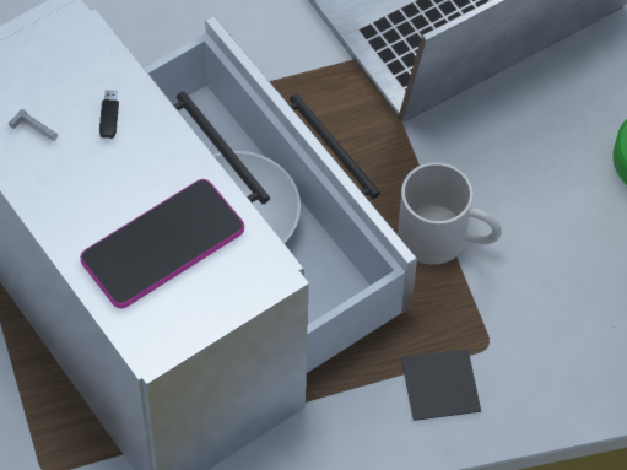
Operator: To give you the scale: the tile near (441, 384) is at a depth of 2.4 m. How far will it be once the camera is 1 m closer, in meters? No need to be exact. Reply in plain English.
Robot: Going by the figure you gave, it's 1.4 m.
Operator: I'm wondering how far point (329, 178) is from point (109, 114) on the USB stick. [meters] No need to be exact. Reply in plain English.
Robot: I get 0.3 m.
